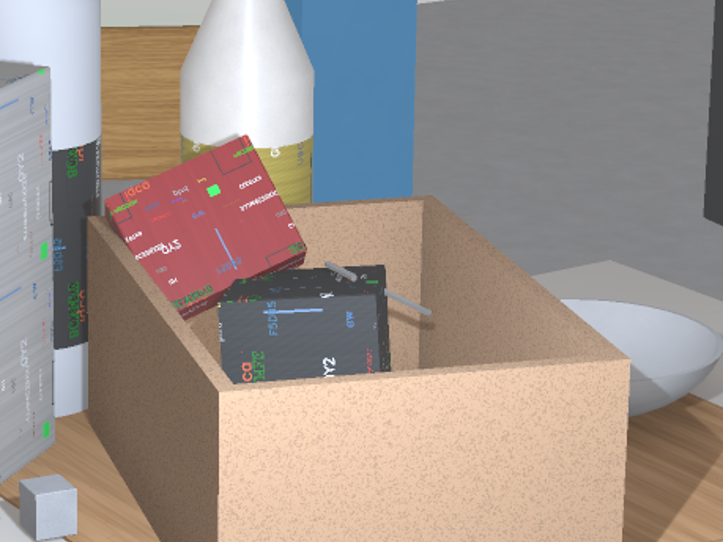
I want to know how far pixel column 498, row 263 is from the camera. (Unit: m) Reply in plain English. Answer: The camera is 1.48m from pixel column 498, row 263.
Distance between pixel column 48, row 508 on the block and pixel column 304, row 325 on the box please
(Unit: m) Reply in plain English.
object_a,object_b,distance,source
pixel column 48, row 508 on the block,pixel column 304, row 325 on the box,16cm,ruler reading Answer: It comes to 0.16m.
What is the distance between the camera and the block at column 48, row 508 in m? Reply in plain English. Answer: Depth: 1.43m.
